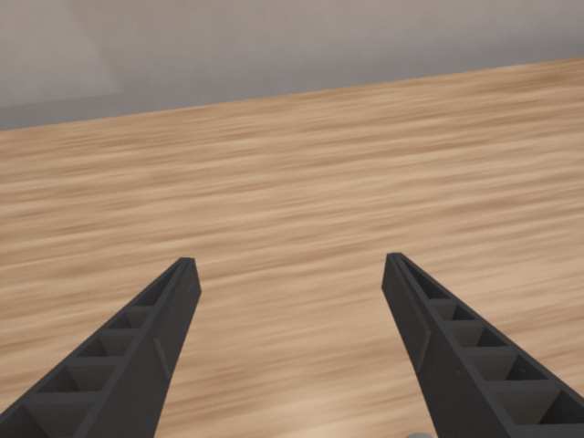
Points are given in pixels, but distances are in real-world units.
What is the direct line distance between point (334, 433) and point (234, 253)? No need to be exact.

About 3 in, straight-line.

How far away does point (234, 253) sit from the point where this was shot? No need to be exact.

Somewhere near 5 in.

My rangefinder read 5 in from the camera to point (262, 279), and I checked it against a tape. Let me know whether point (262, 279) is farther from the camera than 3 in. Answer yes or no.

Yes.

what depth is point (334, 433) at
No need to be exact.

That's 4 in.

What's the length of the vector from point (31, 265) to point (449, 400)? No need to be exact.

I get 6 in.

